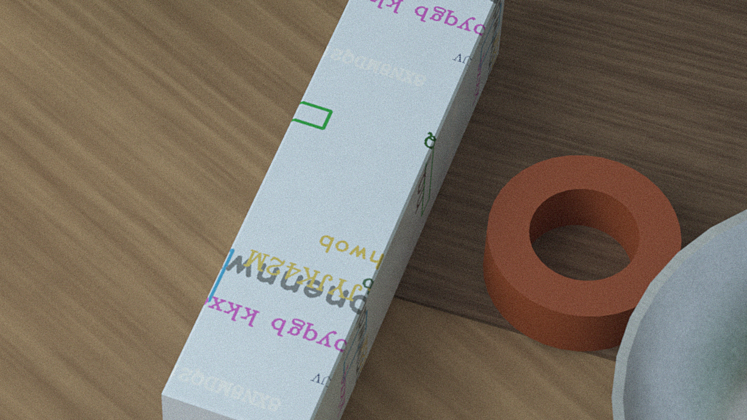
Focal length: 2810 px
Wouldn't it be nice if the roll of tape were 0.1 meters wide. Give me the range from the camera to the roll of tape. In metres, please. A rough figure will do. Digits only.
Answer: 0.83
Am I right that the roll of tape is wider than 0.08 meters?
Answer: No
